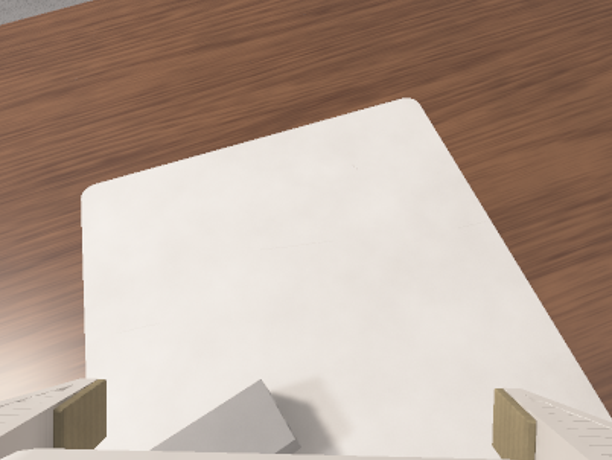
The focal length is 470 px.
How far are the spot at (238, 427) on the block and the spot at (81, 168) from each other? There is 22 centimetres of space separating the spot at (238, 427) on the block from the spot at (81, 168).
22 centimetres

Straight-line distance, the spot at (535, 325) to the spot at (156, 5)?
~40.6 centimetres

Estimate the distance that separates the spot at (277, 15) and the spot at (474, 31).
~16.1 centimetres

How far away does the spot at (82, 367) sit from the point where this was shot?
~25 centimetres

